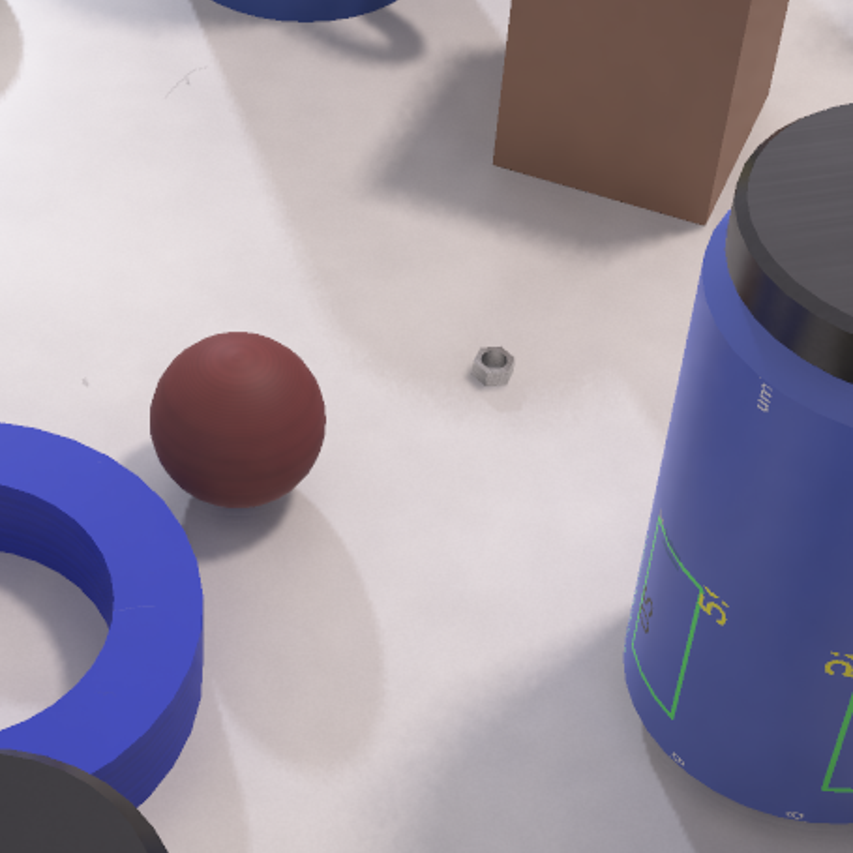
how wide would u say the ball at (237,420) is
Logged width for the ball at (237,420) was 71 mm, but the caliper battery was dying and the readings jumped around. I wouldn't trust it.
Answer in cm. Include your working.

Distance ≈ 54.5 cm
Endpoints: (150, 419), (325, 419)
Span in pixels = 325 - 150 = 175 px
Focal length ≈ 2290 px
True span = distance * span in pixels / focal length = 54.5 * 175 / 2290 = 4.2 cm
